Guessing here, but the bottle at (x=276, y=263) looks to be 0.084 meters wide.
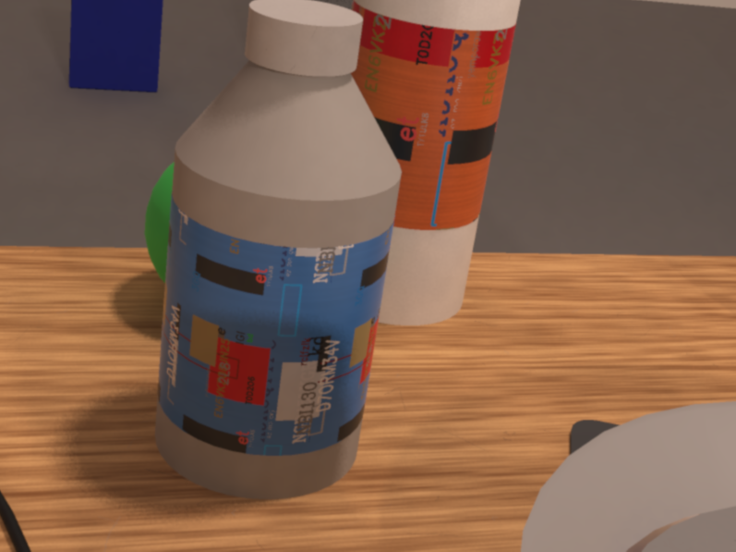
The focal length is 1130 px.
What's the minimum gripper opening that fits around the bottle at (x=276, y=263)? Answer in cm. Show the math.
Depth: about 31.1 cm
Edges: (169, 232), (386, 265)
Size in pixels = sqrt((386 - 169)^2 + (265 - 232)^2) = 219 px
Actual size = depth * size in pixels / focal length = 31.1 * 219 / 1130 = 6.0 cm
